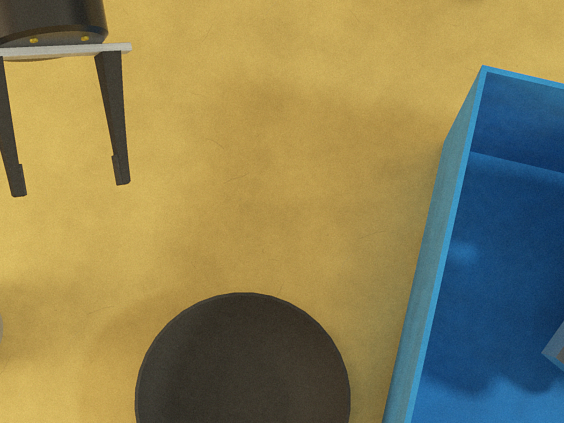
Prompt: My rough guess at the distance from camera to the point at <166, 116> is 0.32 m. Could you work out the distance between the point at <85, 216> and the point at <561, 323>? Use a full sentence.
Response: Between the point at <85, 216> and the point at <561, 323>, the distance is 0.45 m.

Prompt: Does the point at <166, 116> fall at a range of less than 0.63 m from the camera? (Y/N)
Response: N

